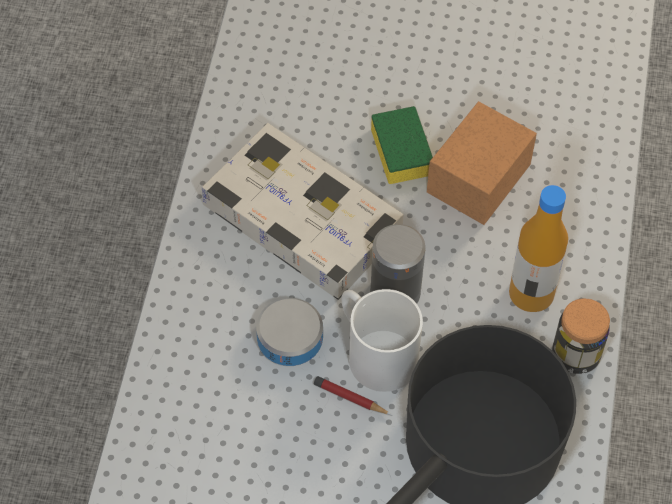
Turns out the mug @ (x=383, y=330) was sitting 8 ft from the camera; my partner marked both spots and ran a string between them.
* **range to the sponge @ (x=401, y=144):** 8 ft
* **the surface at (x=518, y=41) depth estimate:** 9 ft
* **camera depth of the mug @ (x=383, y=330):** 8 ft
